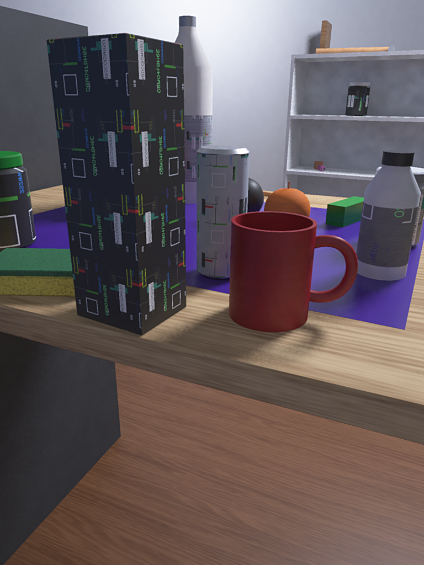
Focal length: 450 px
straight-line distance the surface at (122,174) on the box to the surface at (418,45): 163.2 inches.
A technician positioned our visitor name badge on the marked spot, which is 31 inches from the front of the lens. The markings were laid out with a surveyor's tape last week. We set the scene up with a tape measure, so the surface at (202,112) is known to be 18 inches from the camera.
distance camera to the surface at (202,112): 18 inches.
